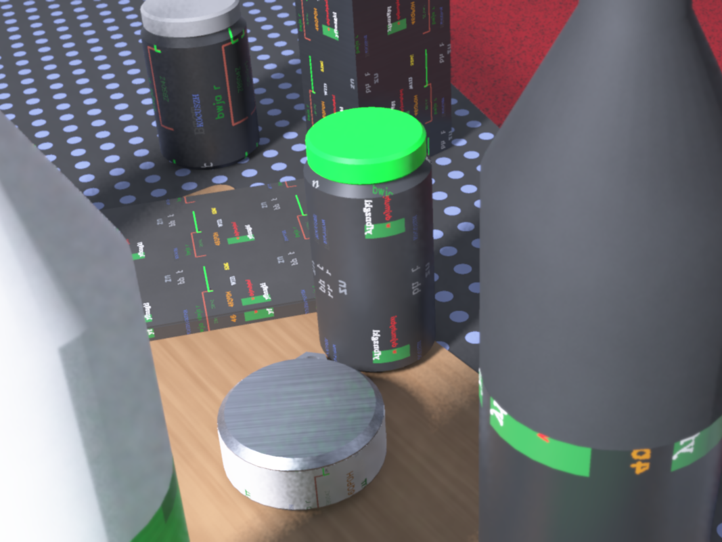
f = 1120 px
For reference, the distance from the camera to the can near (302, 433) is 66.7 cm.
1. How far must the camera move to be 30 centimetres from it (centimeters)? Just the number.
36.7
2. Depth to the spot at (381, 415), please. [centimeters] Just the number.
68.3
